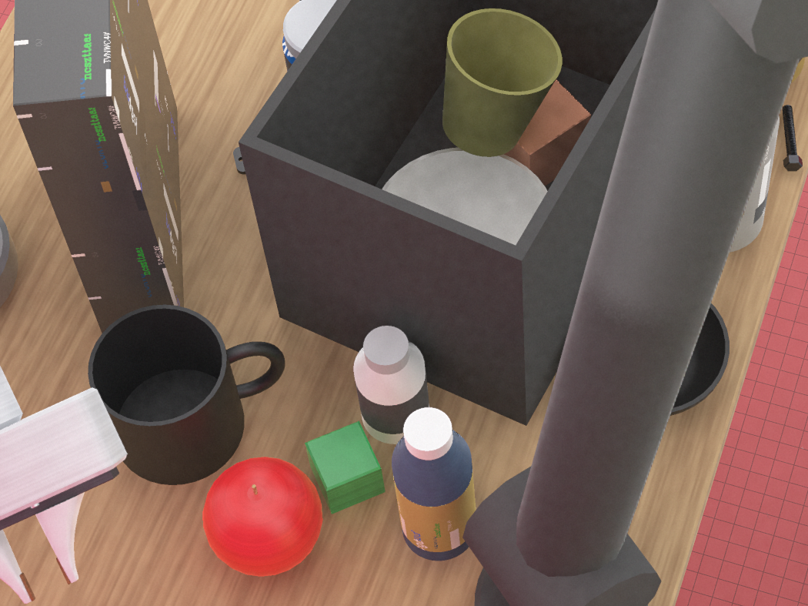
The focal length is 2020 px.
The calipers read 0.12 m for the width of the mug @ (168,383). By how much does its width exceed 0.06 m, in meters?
0.06
